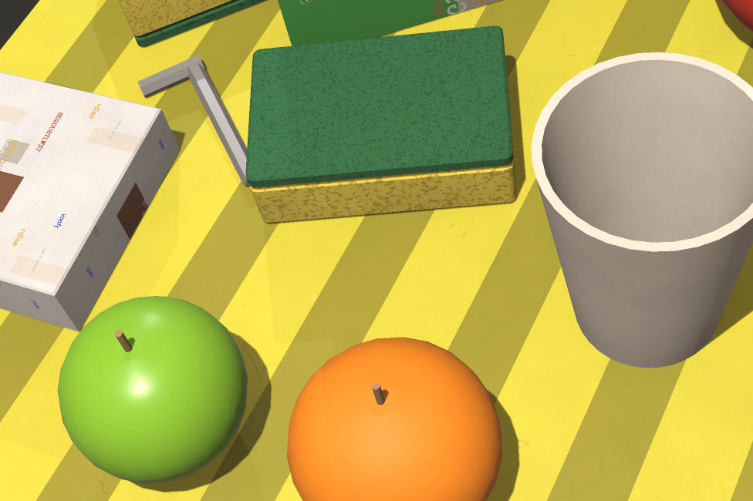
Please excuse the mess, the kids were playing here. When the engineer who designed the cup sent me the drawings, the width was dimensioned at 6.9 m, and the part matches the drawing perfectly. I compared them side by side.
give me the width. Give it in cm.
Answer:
About 6.9 cm, going by the photo. Is 6.9 m a typo?
